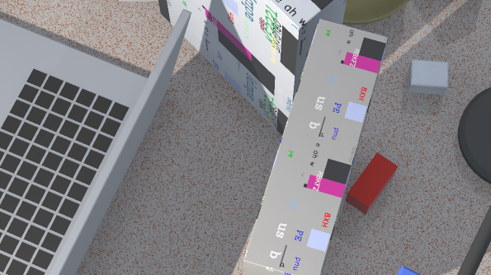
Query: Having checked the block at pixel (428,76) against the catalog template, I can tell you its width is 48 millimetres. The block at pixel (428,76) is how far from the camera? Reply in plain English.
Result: The depth is 1316 millimetres.
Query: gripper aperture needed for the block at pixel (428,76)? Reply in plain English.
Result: 48 millimetres
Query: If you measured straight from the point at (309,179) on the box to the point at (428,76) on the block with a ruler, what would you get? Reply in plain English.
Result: 420 millimetres
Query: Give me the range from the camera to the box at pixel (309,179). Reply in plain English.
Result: The depth is 943 millimetres.
